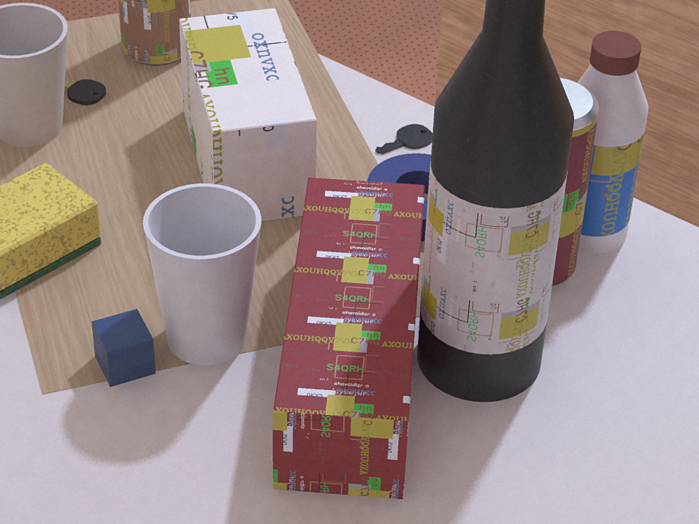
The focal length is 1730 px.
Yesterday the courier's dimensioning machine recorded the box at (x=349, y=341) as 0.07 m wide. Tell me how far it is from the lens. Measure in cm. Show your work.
Physical size = 7.0 cm (from the question)
Edge pixels: (284, 333), (413, 342)
Size in the image = sqrt((413 - 284)**2 + (342 - 333)**2) = 129 px
Depth = focal length * physical size / size in the image = 1730 * 7.0 / 129 = 93.9 cm
